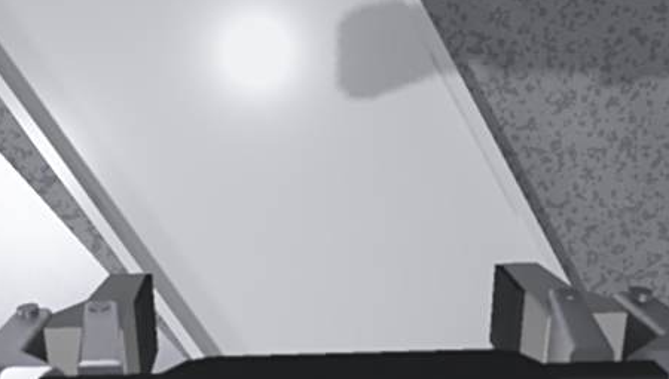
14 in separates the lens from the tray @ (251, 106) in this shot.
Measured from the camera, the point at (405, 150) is 14.7 in away.
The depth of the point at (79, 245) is 14.5 in.
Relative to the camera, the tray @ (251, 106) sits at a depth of 14 in.
